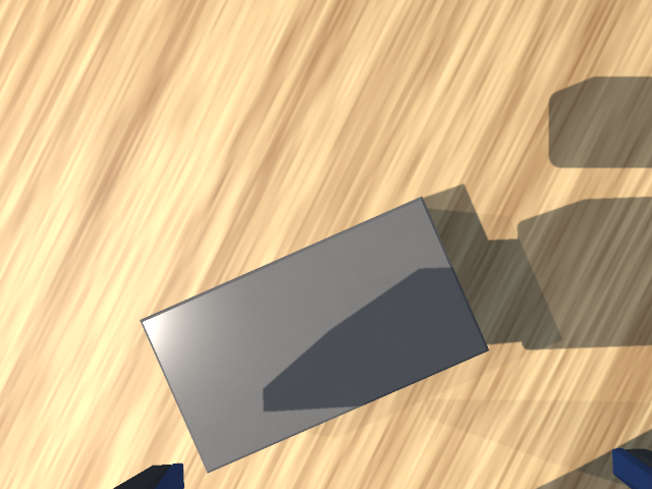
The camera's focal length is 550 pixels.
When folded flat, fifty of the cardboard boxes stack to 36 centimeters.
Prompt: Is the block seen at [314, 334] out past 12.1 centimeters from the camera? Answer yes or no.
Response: Yes.

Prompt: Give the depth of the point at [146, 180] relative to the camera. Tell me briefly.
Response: Its depth is about 19.7 centimeters.

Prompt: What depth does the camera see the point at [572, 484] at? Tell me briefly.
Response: Around 19.8 centimeters.

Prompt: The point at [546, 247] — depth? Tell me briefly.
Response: Somewhere near 19.7 centimeters.

